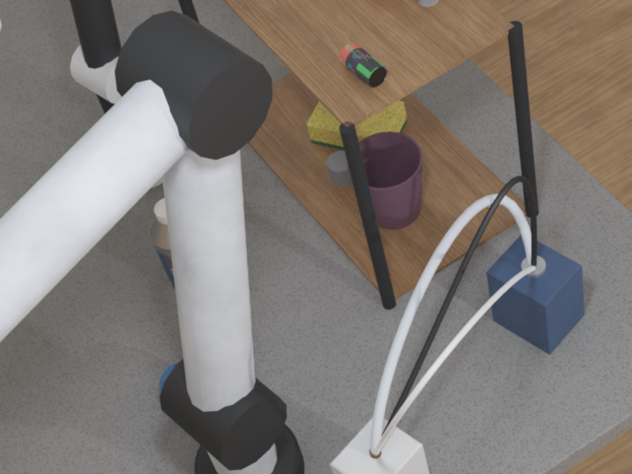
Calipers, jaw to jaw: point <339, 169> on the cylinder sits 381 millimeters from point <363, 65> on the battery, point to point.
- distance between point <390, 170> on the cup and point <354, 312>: 215 millimeters
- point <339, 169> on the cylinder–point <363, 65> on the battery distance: 381 millimeters
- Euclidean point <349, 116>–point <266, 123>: 511 millimeters
